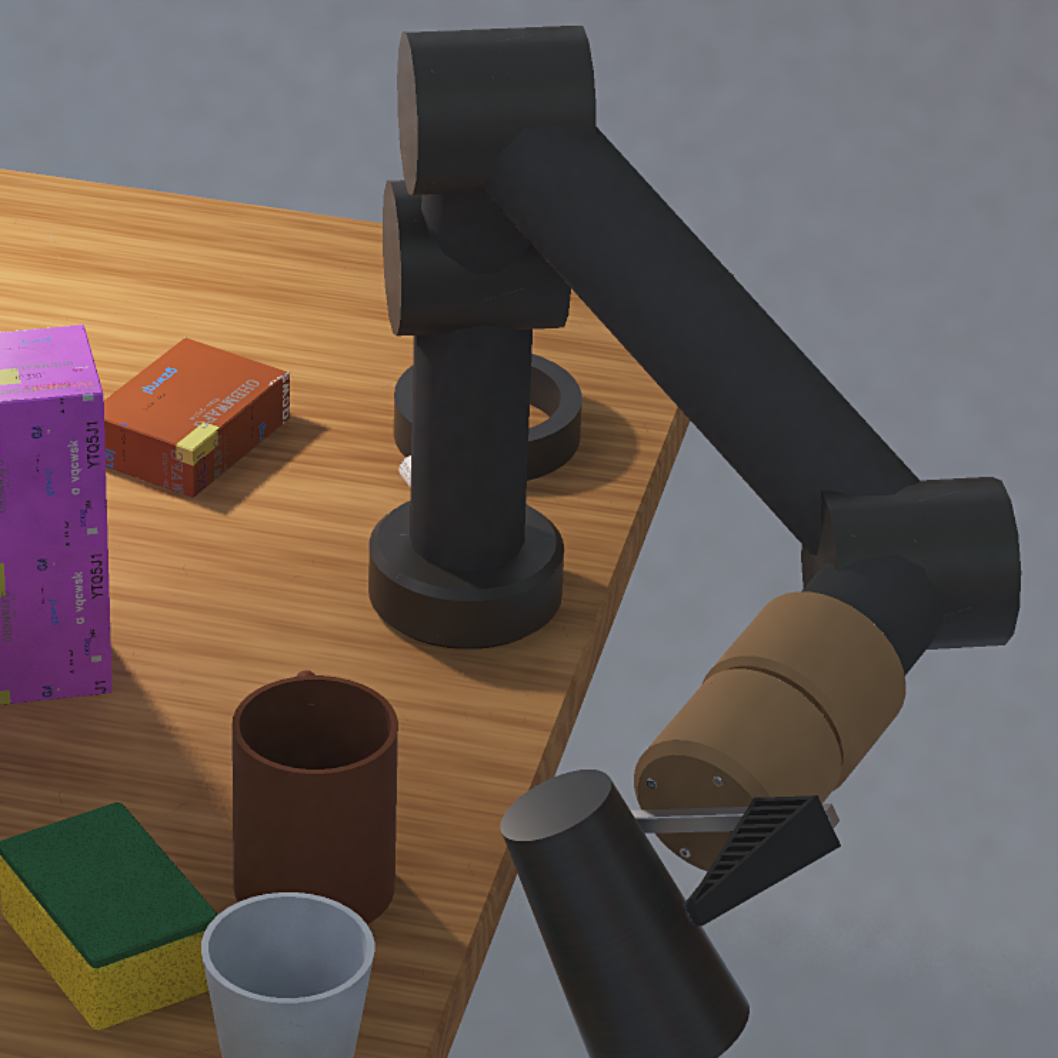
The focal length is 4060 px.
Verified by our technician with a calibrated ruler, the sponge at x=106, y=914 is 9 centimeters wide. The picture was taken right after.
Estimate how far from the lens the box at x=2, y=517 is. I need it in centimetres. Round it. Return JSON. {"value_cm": 238}
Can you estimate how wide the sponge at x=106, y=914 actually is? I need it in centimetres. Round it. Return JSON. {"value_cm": 9}
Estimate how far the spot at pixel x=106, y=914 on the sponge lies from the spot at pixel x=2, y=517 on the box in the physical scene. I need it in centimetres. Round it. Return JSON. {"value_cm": 29}
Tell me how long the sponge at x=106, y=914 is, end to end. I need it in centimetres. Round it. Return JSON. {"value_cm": 13}
